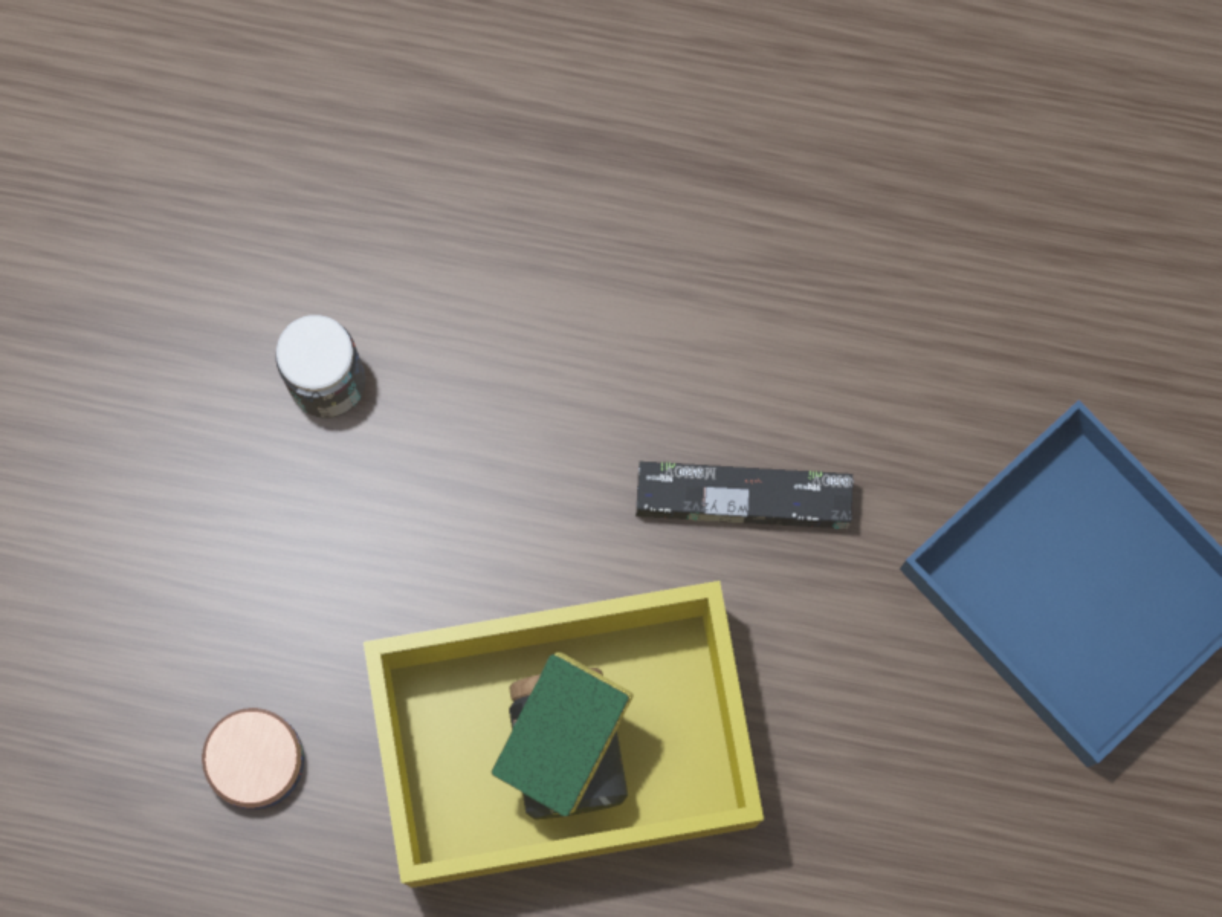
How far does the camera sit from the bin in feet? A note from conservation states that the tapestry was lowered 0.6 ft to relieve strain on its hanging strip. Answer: The depth is 7.8 ft.
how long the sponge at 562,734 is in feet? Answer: close to 0.4 ft
